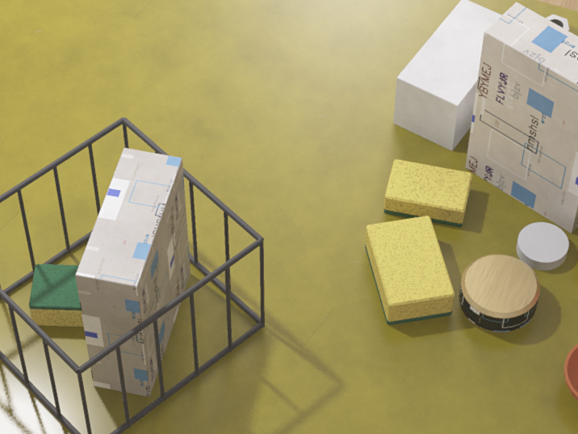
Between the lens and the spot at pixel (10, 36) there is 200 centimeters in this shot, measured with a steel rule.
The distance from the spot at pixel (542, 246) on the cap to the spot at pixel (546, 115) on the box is 15 centimeters.
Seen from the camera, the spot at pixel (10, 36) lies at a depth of 200 centimeters.
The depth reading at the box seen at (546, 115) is 172 centimeters.
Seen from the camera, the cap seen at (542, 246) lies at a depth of 178 centimeters.
